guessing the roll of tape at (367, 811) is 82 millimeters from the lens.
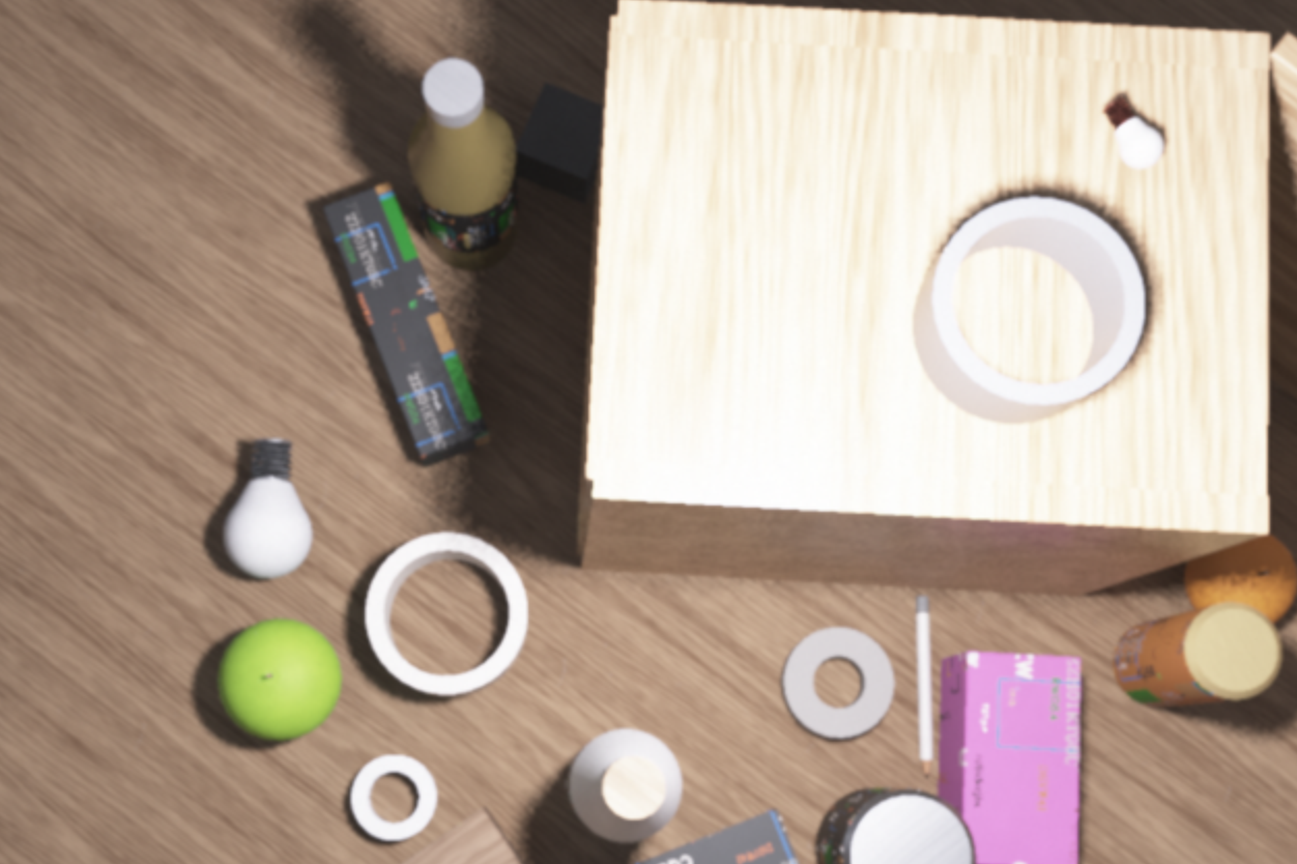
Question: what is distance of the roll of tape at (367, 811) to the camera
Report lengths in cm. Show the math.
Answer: Physical span ≈ 5.0 cm
Edge pixels: (353, 797), (436, 797)
Span in the image = 436 - 353 = 83 px
Focal length ≈ 1780 px
Depth = focal length × physical span / span in the image = 1780 × 5.0 / 83 = 107.2 cm
